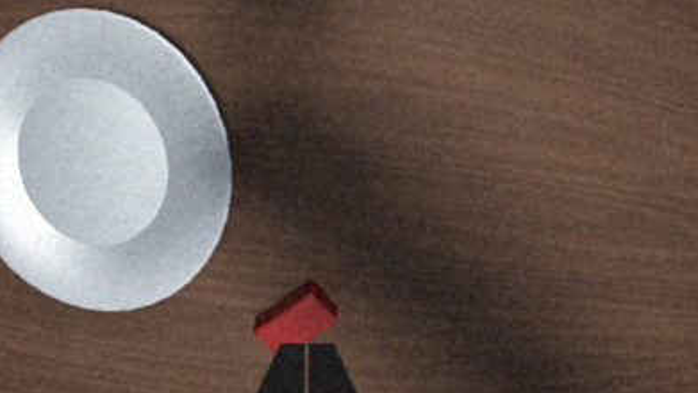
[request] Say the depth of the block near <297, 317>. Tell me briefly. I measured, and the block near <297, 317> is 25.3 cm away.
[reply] Depth: 25.3 cm.
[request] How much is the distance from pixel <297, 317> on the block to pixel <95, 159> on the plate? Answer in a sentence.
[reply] I get 14 cm.
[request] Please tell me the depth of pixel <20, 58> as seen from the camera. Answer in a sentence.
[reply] The depth is 20.2 cm.
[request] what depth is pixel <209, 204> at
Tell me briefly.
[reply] 23.4 cm.
